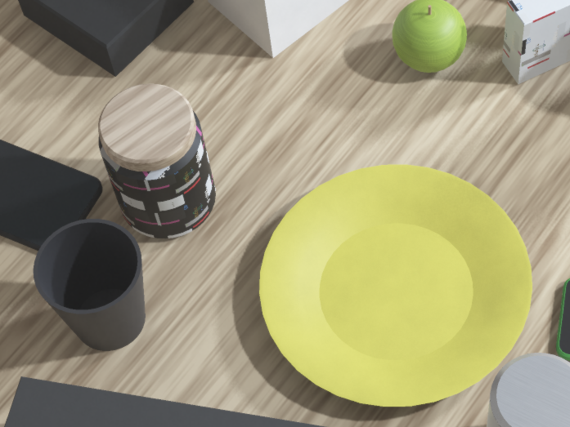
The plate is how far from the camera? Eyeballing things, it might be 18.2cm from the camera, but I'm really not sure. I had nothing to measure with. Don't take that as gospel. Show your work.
True size ≈ 20.6 cm
Opposite edges: (259, 285), (531, 285)
Size in the image = 531 - 259 = 272 px
Focal length ≈ 1460 px
Distance from the camera = focal length * true size / size in the image = 1460 * 20.6 / 272 = 110.6 cm
